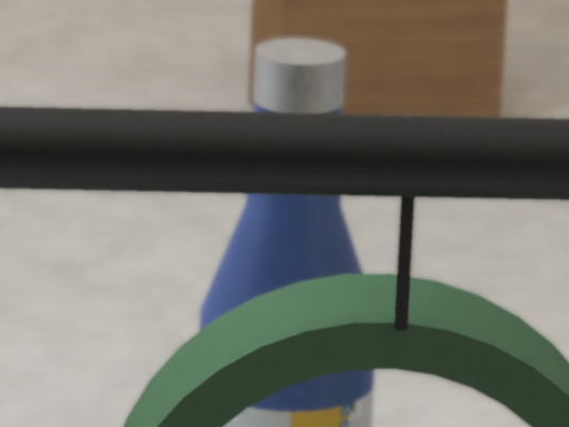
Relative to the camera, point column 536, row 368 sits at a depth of 70.9 centimetres.
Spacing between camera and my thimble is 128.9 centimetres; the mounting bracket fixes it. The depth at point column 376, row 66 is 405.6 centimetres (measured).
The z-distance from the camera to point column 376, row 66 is 405.6 centimetres.
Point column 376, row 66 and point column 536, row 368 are 334.5 centimetres apart.
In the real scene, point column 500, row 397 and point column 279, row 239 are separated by 67.8 centimetres, point to point.
